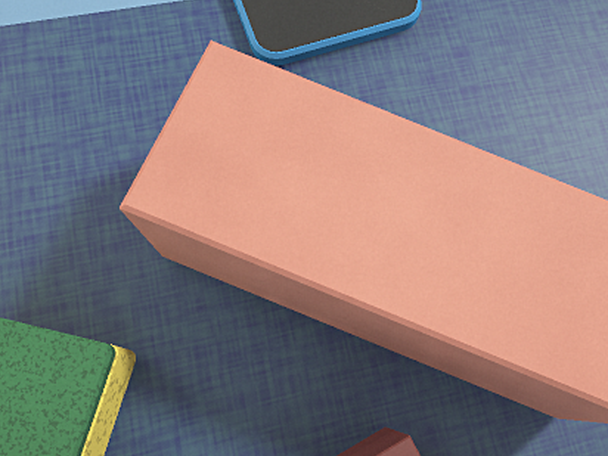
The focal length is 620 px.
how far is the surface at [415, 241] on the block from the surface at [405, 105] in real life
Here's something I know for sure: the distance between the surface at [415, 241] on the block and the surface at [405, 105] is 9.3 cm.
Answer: 9.3 cm
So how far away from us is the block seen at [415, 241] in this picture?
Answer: 16 cm
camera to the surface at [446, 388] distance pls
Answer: 21.1 cm
